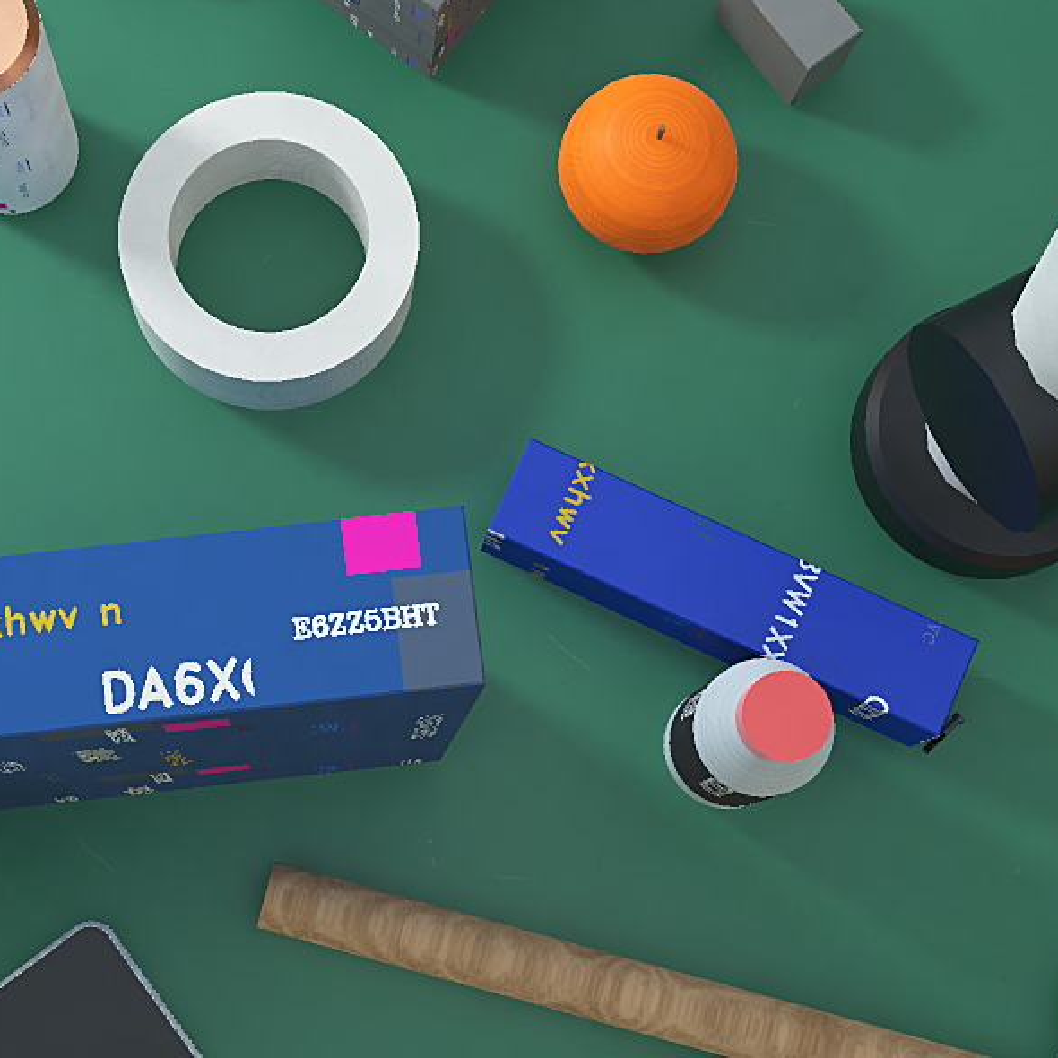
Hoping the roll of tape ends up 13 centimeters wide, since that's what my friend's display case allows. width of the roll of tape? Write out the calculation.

Depth: about 88.0 cm
Edges: (119, 242), (416, 259)
Apparent span = sqrt((416 - 119)^2 + (259 - 242)^2) = 297 px
Focal length: about 2340 px
True span = depth * apparent span / focal length = 88.0 * 297 / 2340 = 11.2 cm
